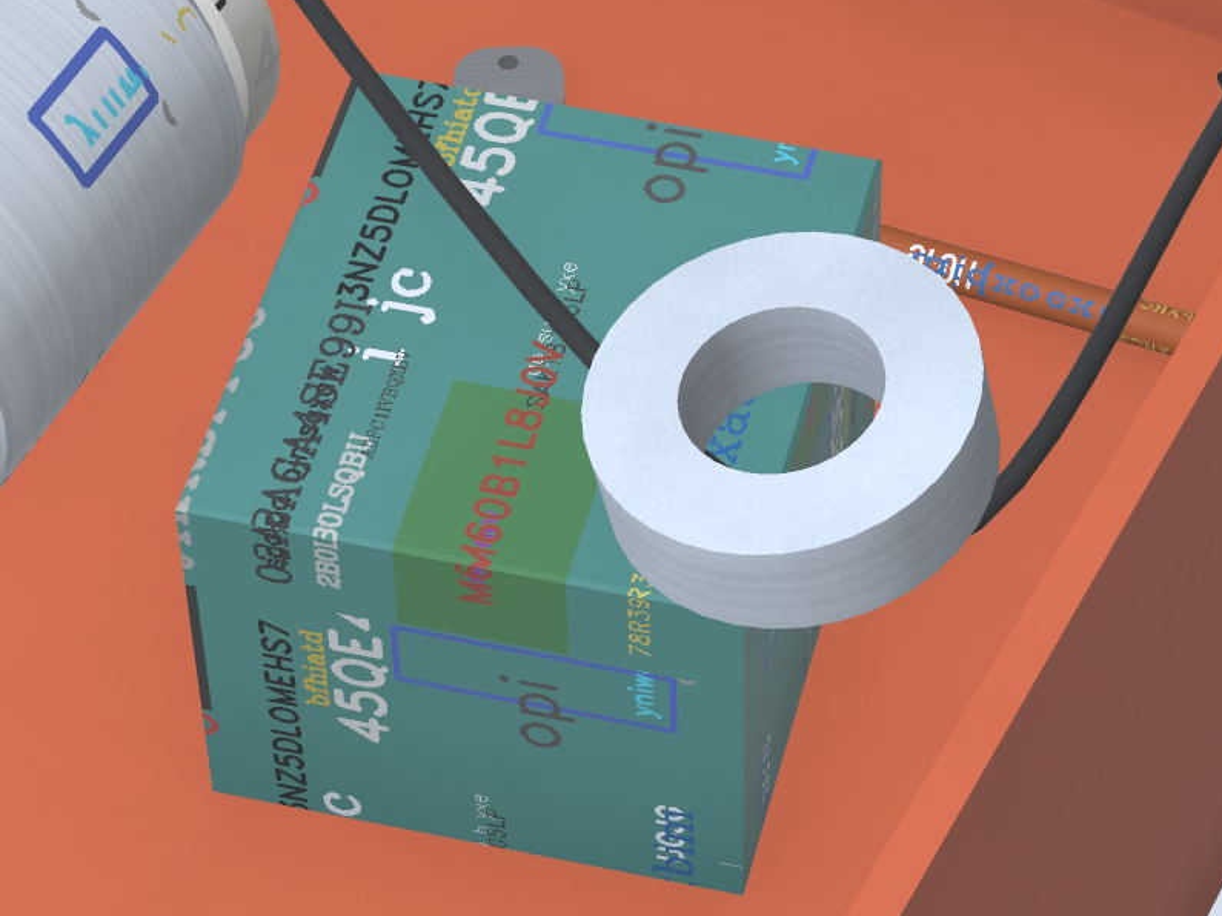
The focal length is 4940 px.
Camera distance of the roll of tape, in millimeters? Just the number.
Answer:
730
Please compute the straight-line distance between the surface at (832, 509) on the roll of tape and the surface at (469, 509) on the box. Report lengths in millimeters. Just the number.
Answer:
80
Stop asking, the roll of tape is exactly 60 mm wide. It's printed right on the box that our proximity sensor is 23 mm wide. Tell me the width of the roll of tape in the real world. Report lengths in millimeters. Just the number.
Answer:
60
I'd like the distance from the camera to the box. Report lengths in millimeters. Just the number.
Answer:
780
